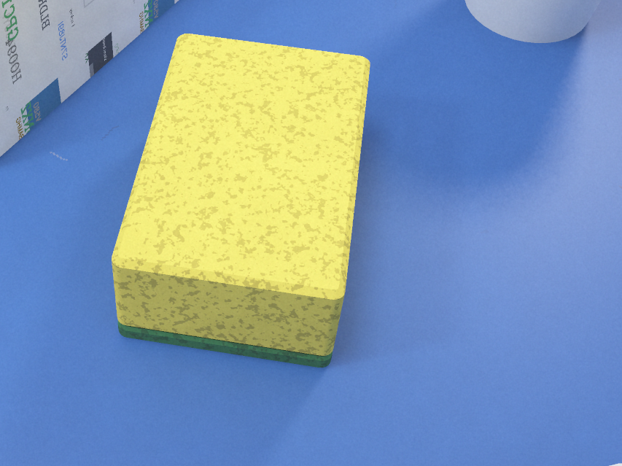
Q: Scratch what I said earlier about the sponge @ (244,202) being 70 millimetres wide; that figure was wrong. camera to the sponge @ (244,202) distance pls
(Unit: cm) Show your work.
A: Actual size ≈ 6.8 cm
Endpoints: (135, 179), (353, 213)
Apparent size = √((353 − 135)² + (213 − 179)²) = 221 px
Focal length ≈ 1010 px
Distance from the camera = focal length × actual size / apparent size = 1010 × 6.8 / 221 = 31.1 cm
